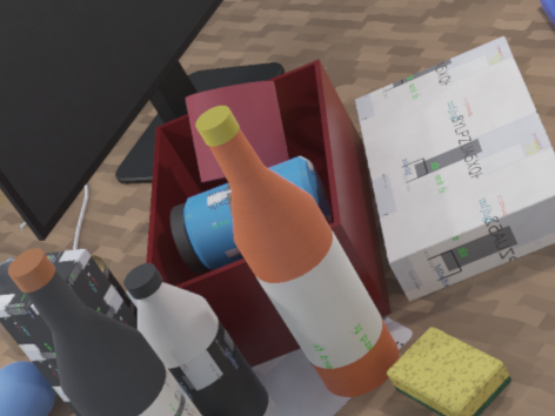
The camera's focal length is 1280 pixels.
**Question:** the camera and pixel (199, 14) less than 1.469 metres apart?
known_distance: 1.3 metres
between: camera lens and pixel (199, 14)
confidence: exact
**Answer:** Yes.

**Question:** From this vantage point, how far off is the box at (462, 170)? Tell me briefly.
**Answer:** It's 0.985 metres away.

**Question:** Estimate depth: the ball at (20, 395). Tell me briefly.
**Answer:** The depth is 1.026 metres.

